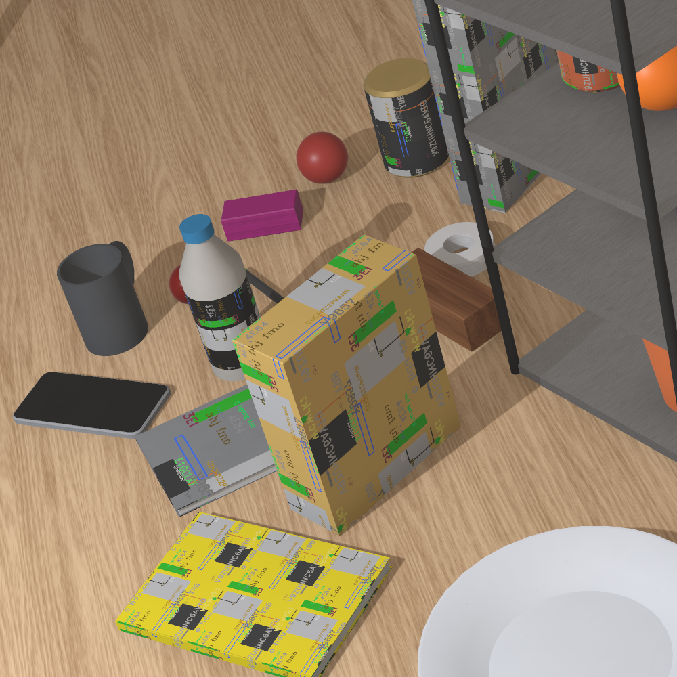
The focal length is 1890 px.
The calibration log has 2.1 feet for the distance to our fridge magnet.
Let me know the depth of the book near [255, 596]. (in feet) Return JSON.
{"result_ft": 5.2}
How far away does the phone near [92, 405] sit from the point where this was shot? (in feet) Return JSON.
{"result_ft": 6}
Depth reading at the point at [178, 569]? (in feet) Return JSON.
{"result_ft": 5.3}
